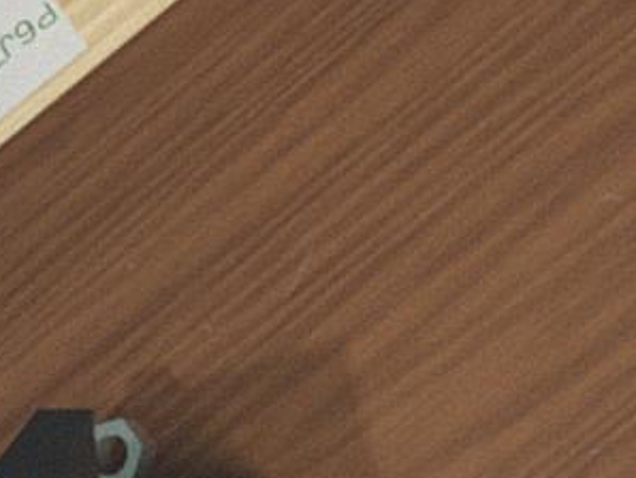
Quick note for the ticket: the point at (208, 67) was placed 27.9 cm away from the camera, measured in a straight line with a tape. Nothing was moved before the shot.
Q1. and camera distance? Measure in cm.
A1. 27.9 cm

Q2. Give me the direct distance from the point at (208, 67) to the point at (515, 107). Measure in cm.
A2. 11.1 cm

